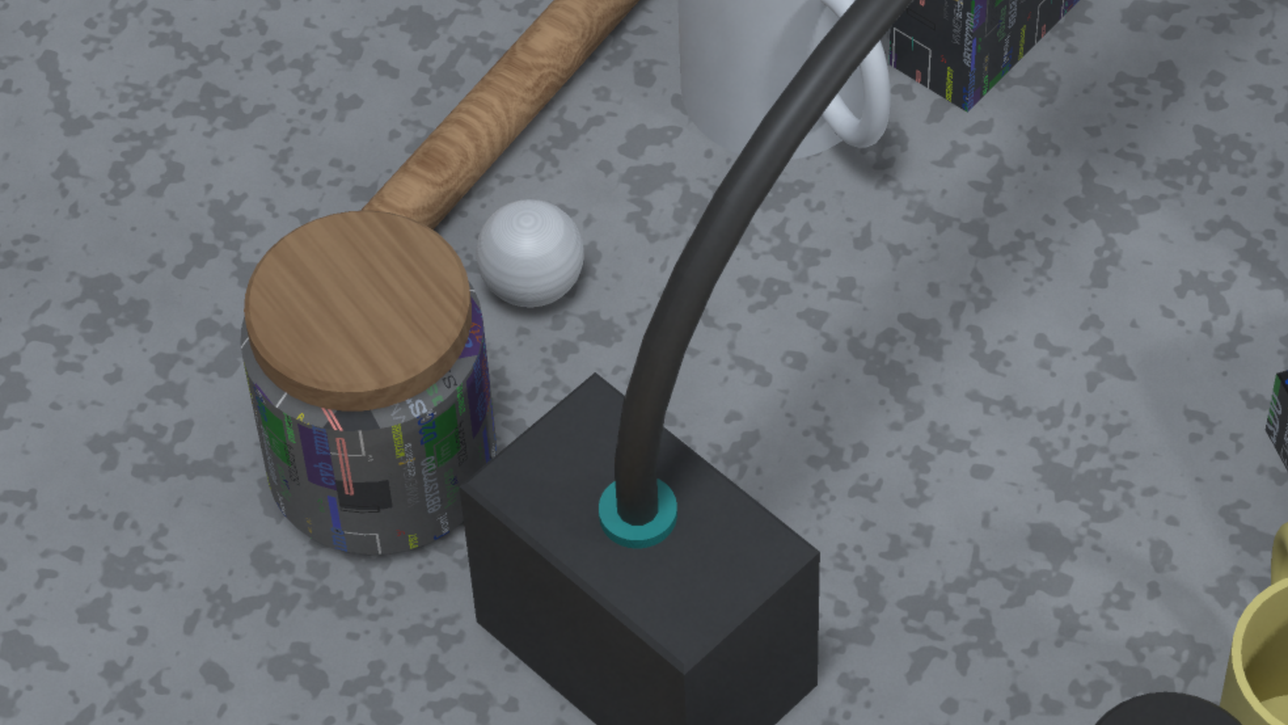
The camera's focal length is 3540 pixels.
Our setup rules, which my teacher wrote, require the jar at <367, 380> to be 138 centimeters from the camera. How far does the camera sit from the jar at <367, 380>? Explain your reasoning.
Actual size ≈ 8.0 cm
Opposite edges: (252, 401), (486, 362)
Size in pixels = √((486 − 252)² + (401 − 362)²) = 237 px
Distance from the camera = focal length × actual size ÷ size in pixels = 3540 × 8.0 ÷ 237 = 119.5 cm
